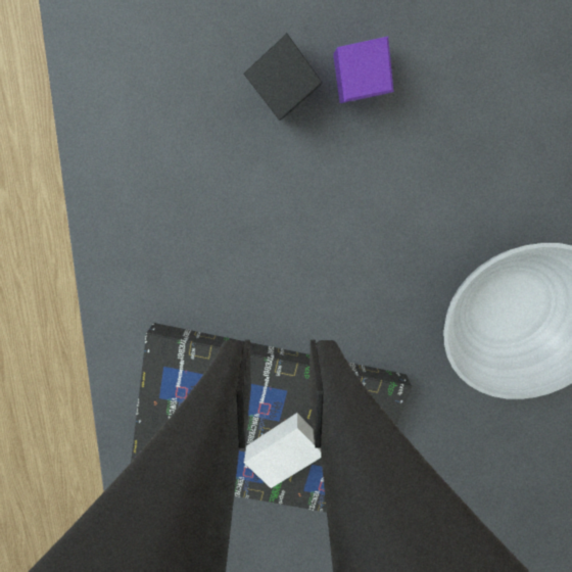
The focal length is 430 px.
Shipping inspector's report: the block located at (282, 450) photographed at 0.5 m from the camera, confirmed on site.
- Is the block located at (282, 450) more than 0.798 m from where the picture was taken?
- no
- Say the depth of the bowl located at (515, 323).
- approx. 0.492 m
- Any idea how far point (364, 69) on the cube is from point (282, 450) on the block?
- approx. 0.403 m
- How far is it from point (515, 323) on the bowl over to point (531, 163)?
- approx. 0.175 m
